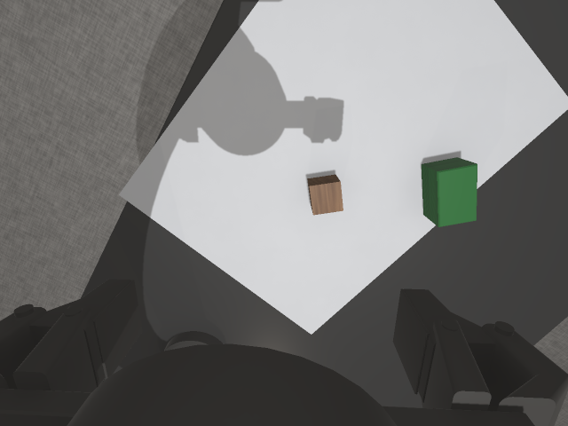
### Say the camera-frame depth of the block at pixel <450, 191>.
Approximately 30.5 cm.

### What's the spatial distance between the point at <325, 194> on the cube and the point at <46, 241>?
Close to 135.7 cm.

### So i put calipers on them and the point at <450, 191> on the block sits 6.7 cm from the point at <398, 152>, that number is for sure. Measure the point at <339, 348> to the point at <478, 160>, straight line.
I get 29.7 cm.

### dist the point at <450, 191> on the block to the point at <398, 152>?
Based on your figure, 6.7 cm.

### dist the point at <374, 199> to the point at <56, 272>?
Straight line: 143.5 cm.

